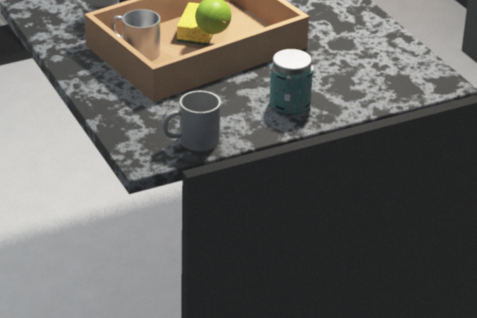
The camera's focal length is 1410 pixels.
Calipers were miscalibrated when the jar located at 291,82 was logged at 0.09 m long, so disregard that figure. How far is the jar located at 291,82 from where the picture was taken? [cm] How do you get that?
Real span ≈ 12.4 cm
Opposite edges: (289, 114), (292, 49)
Span in the image = √((292 - 289)² + (114 - 49)²) = 65 px
Distance from the camera = focal length · real span / span in the image = 1410 · 12.4 / 65 = 269.0 cm
